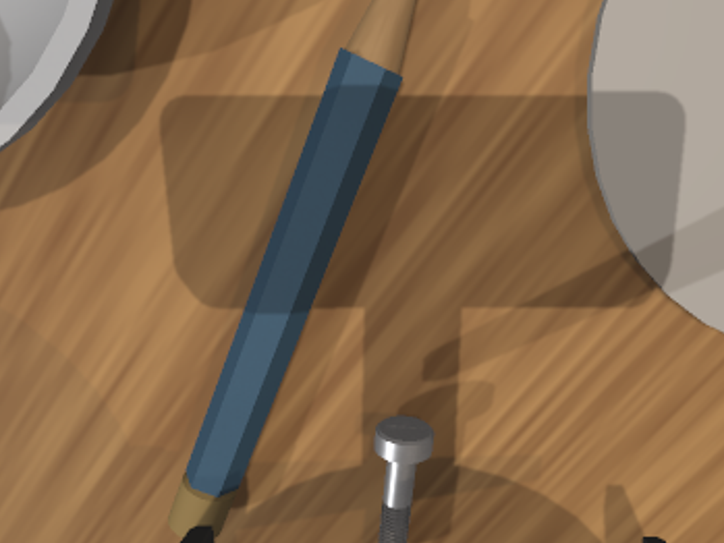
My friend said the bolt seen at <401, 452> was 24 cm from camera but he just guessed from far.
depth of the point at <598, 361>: 12.6 cm
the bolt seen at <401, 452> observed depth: 12.3 cm
